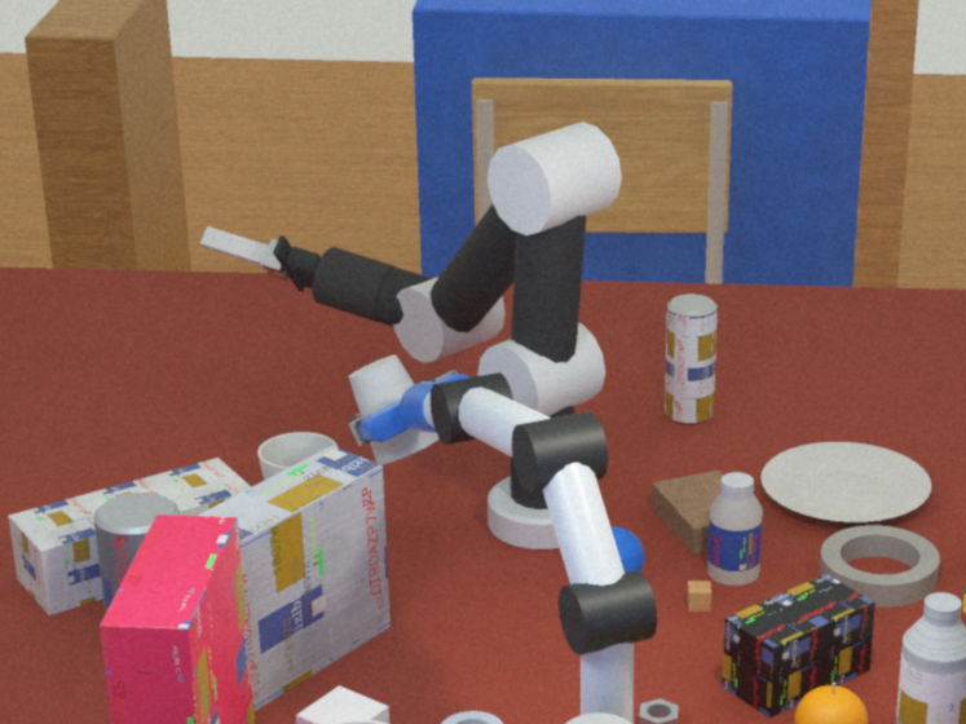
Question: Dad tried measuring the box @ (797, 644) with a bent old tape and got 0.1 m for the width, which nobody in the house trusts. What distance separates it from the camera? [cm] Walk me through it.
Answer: Actual size ~ 8.6 cm
Endpoints: (777, 596), (817, 687)
Size in the image = sqrt((817 - 777)**2 + (687 - 596)**2) = 99 px
Focal length ~ 2180 px
Distance from the camera = focal length * actual size / size in the image = 2180 * 8.6 / 99 = 189.4 cm
